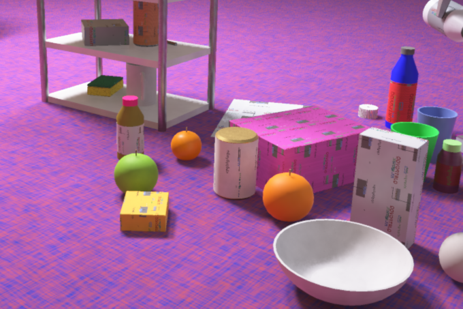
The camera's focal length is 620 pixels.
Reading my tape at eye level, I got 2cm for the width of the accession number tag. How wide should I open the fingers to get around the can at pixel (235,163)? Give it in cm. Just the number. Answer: 7
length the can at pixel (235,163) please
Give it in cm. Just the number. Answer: 12
